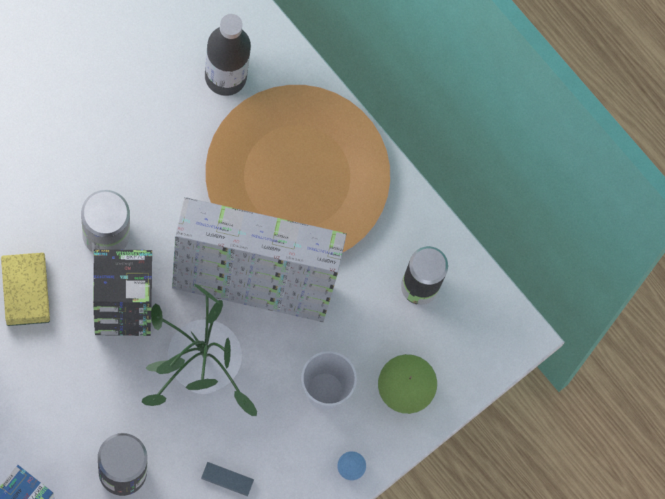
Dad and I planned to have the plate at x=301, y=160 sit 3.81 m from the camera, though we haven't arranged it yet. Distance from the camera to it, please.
4.16 m.
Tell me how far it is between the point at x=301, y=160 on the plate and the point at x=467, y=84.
0.26 m.
